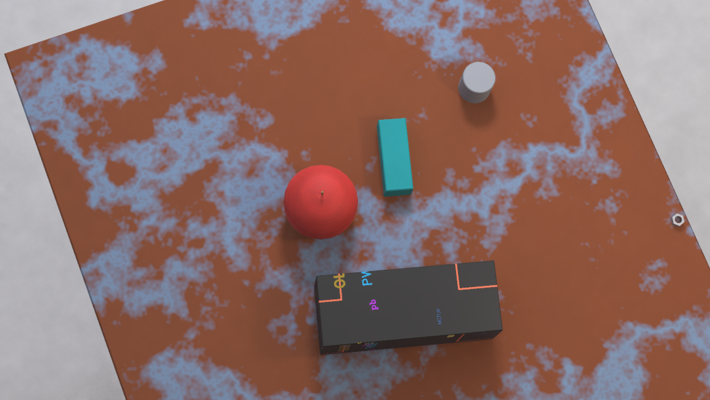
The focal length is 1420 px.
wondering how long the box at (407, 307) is approx. 19 cm
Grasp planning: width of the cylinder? approx. 4 cm
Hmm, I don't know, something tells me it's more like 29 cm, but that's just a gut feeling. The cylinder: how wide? approx. 4 cm
